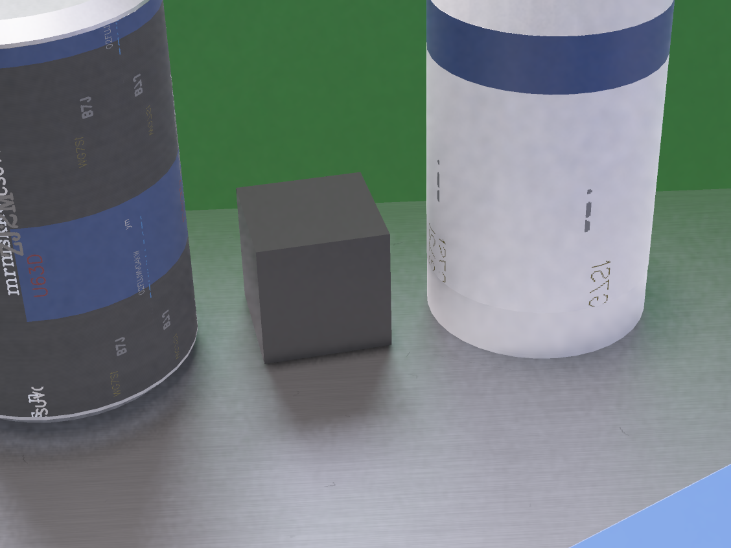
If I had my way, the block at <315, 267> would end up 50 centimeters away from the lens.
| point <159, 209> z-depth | 34.9 centimeters |
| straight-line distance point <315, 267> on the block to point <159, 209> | 4.6 centimeters |
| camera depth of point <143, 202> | 34.3 centimeters |
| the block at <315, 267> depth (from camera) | 37 centimeters |
